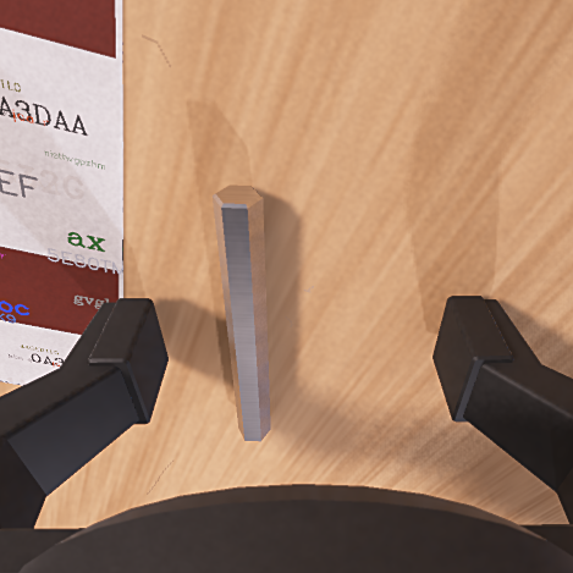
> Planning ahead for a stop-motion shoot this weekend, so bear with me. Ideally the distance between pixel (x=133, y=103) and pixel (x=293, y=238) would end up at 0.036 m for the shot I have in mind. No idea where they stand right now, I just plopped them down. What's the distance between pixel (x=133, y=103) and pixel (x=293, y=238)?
0.039 m
